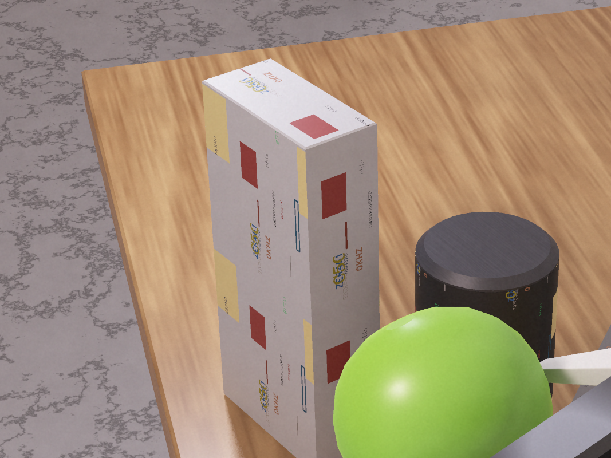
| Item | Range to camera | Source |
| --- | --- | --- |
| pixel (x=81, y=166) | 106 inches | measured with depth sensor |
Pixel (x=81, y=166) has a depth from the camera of 106 inches.
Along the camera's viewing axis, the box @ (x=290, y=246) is 31.6 inches out.
